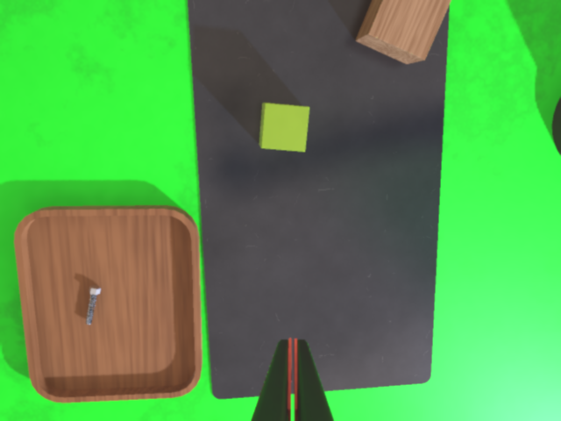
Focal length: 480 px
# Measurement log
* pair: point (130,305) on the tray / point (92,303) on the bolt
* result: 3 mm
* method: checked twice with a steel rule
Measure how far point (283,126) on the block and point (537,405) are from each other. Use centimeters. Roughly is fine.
about 37 centimeters
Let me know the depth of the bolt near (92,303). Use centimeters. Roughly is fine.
about 39 centimeters
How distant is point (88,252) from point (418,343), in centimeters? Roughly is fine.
about 30 centimeters
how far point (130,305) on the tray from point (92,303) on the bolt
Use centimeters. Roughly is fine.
About 3 centimeters, going by the photo. Is 3 mm a typo?
